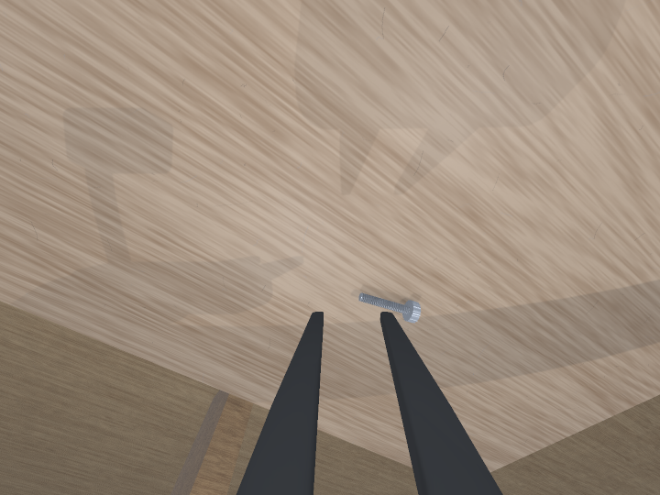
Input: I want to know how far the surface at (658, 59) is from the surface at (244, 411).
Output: Around 1.641 metres
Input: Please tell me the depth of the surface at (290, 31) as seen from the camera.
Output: Around 0.178 metres
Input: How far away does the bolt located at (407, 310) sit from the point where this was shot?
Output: Around 0.272 metres
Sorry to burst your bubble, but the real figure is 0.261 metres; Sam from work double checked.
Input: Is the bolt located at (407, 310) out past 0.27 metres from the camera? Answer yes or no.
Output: No
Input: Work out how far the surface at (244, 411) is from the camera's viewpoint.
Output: Around 1.23 metres
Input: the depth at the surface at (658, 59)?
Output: Around 0.173 metres
